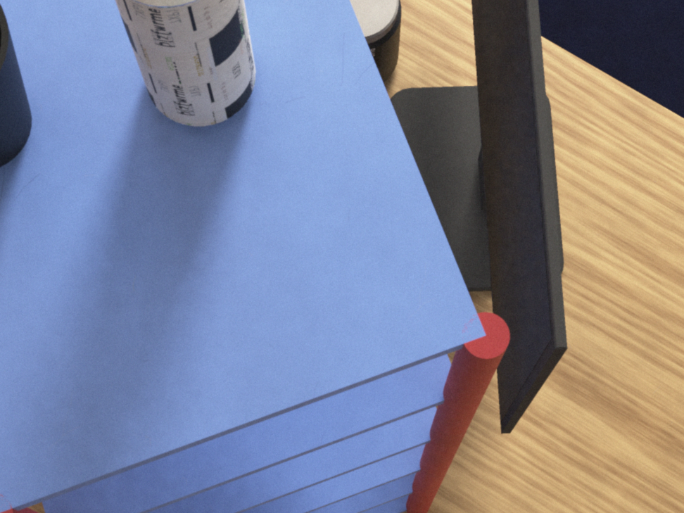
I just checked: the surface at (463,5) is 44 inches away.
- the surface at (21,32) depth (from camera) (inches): 20
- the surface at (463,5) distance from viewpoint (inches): 44
